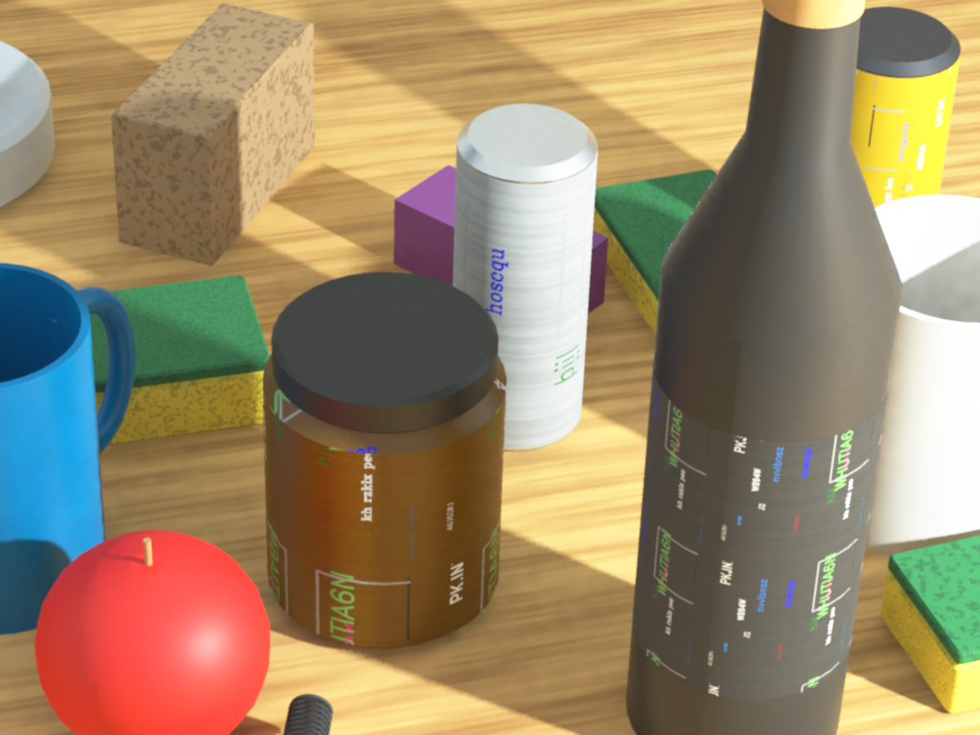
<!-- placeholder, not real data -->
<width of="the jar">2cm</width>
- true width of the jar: 8.4cm.
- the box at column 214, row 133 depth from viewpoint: 113.9cm.
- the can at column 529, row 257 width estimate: 5.2cm.
